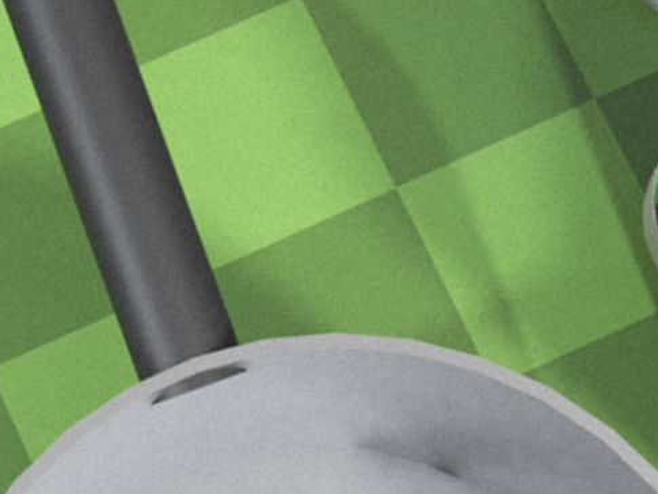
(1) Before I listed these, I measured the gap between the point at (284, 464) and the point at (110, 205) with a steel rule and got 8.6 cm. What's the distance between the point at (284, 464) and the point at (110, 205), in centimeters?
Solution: 8.6
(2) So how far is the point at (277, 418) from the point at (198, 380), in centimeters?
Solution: 4.9
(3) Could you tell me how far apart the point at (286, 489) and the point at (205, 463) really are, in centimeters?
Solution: 1.5
